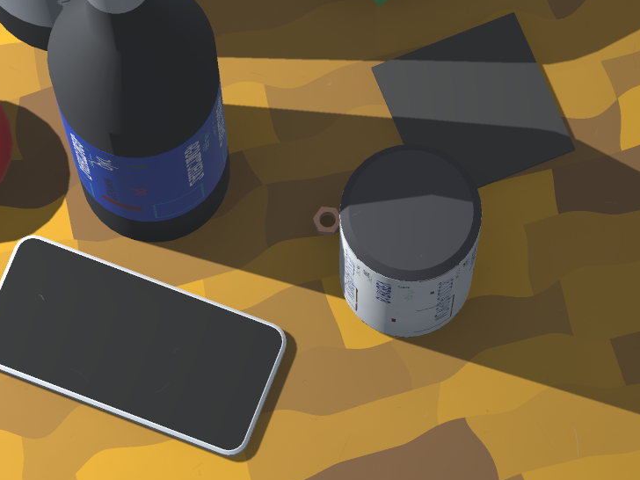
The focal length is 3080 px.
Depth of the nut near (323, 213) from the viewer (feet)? Close to 5.1 feet.
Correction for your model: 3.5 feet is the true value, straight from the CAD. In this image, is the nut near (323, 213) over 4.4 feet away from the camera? no
